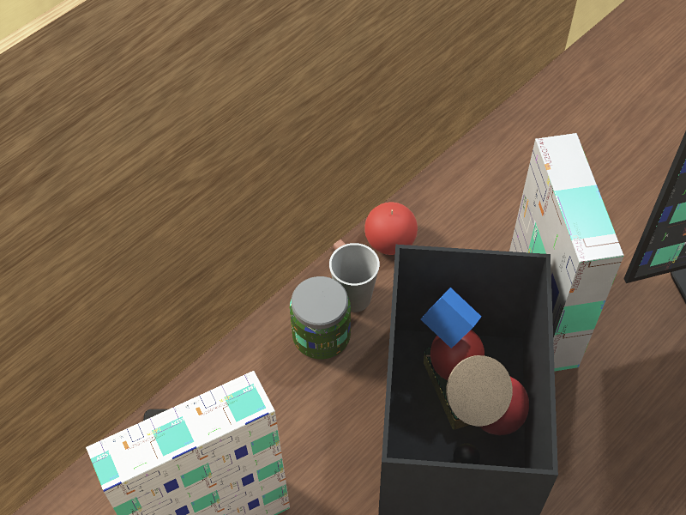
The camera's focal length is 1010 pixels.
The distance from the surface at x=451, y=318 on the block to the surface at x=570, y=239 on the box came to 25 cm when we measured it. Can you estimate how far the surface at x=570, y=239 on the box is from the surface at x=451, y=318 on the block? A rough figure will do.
From the surface at x=451, y=318 on the block to the surface at x=570, y=239 on the box it is 25 cm.
